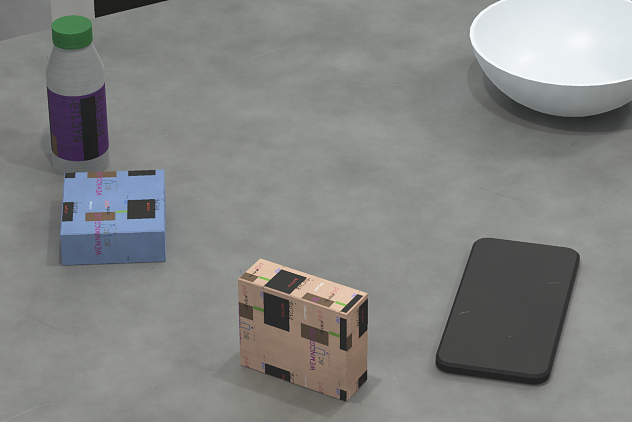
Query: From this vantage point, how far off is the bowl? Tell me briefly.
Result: Maybe 6.2 ft.
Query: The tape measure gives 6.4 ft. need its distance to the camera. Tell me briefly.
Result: Using the given value, 6.4 ft.
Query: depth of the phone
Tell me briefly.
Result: The depth is 5.4 ft.
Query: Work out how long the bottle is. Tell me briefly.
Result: 0.4 ft.
